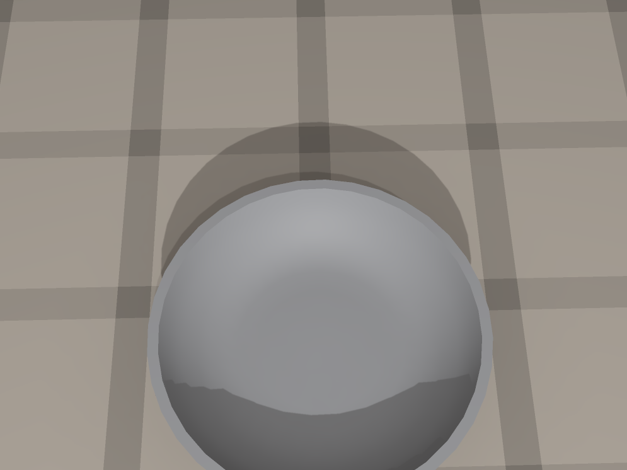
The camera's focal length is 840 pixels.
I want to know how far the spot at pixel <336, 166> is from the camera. 27.7cm
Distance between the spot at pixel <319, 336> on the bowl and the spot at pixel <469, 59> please 11.6cm
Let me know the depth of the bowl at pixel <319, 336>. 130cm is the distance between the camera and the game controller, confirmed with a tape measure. 24.9cm
